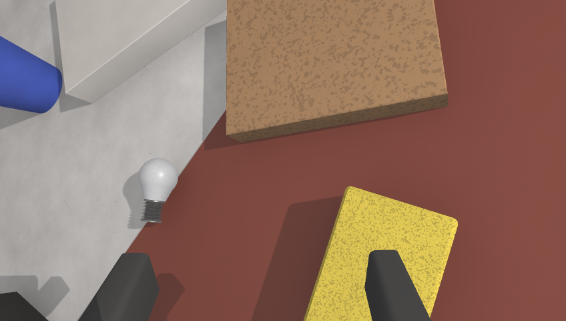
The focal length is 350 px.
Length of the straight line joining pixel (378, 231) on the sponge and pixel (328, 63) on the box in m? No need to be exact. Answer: 0.11 m
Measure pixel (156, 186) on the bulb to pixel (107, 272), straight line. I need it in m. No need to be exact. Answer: 0.11 m
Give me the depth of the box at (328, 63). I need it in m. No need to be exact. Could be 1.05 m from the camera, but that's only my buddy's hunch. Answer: 0.23 m
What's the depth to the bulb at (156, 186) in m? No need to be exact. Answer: 0.27 m
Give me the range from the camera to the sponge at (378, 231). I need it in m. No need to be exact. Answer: 0.18 m
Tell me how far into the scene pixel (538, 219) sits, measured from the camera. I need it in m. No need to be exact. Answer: 0.18 m
